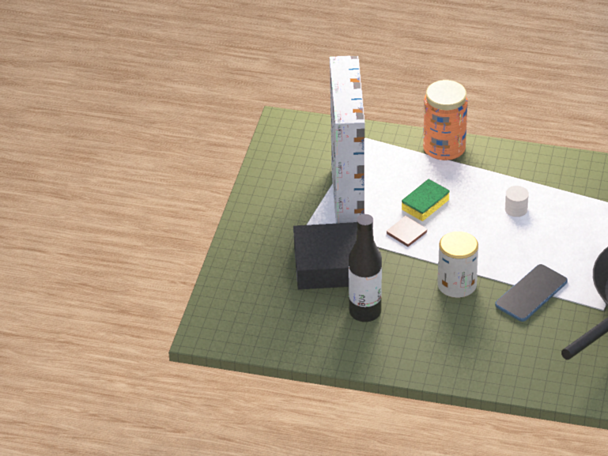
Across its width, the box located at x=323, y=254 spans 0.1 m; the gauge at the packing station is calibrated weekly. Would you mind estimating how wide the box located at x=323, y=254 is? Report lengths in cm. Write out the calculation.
Actual size = 10.0 cm (as stated)
So the width is 10.0 cm.
